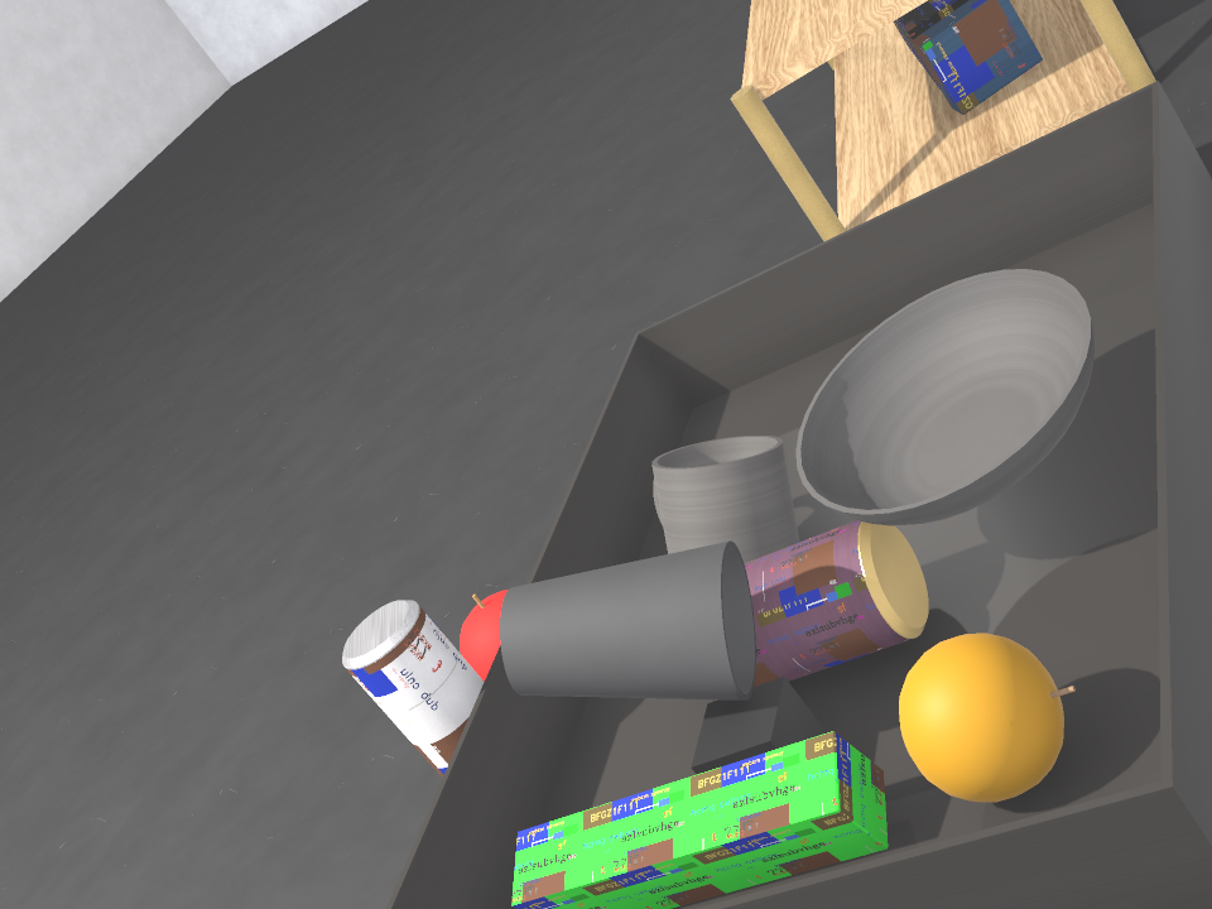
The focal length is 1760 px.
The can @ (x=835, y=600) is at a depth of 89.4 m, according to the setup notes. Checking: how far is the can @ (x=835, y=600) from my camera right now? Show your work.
89.4 m can't be right, so I'll go by the picture.
Actual size ≈ 6.4 cm
Edge pixels: (807, 539), (848, 659)
Apparent size = √((848 - 807)² + (659 - 539)²) = 127 px
Distance from the camera = focal length · actual size / apparent size = 1760 · 6.4 / 127 = 88.7 cm
